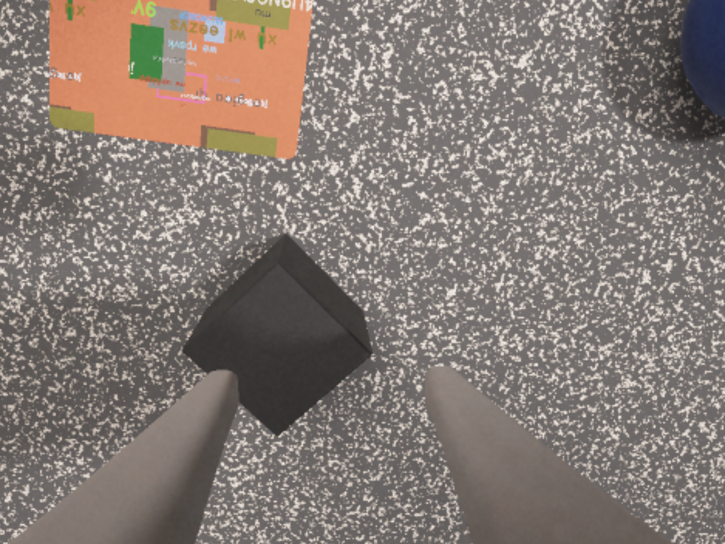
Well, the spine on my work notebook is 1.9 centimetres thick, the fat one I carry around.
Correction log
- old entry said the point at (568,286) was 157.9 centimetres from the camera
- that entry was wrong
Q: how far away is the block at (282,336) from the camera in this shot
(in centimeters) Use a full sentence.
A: The block at (282,336) has a depth from the camera of 17.5 centimetres.
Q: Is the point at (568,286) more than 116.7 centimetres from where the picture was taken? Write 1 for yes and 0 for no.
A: 0
